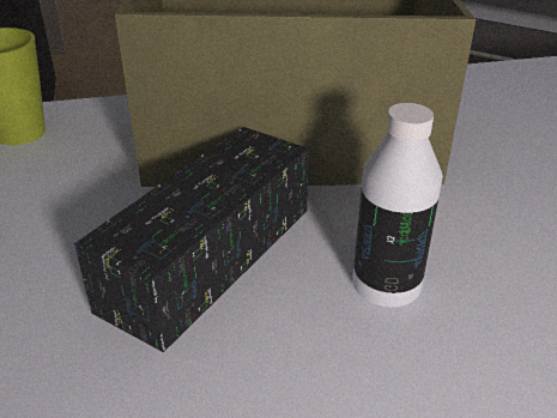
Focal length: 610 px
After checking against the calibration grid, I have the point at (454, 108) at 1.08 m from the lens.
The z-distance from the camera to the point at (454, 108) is 1.08 m.
